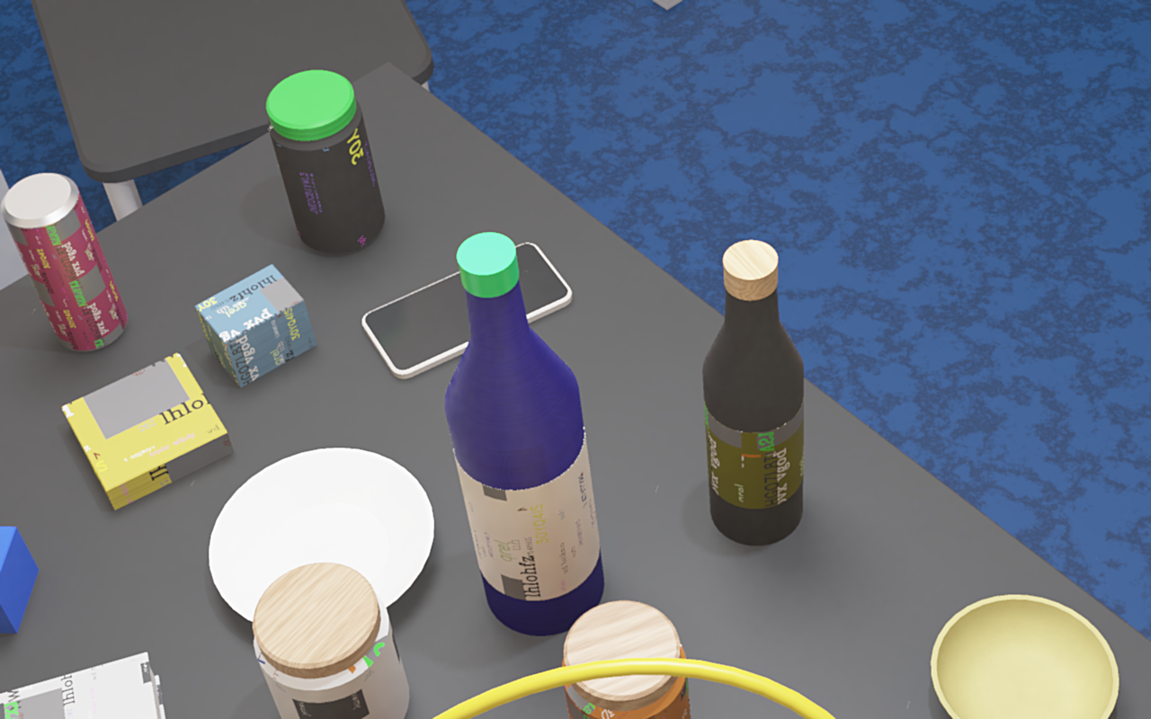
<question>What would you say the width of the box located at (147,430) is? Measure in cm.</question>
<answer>Edge to edge, the box located at (147,430) spans 8.8 cm.</answer>
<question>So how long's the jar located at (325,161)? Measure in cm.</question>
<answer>The true length of the jar located at (325,161), not its pixel size, is 13.7 cm.</answer>
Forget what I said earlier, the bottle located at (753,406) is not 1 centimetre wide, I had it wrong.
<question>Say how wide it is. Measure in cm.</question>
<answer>The width across the bottle located at (753,406) works out to 5.8 cm.</answer>
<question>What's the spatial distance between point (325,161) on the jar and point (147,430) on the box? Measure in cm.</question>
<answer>Taking depth into account, point (325,161) on the jar and point (147,430) on the box are 22.7 cm apart.</answer>
